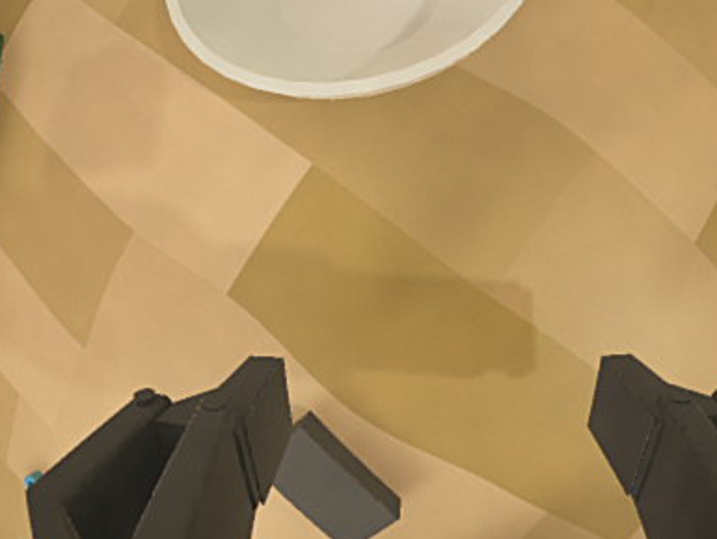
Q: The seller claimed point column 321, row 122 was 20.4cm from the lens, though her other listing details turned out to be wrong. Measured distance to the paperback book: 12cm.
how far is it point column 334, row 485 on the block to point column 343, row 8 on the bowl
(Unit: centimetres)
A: A straight line from point column 334, row 485 on the block to point column 343, row 8 on the bowl would be 14.2cm long.
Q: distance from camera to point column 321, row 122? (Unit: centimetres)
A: The z-distance from the camera to point column 321, row 122 is 12.5cm.
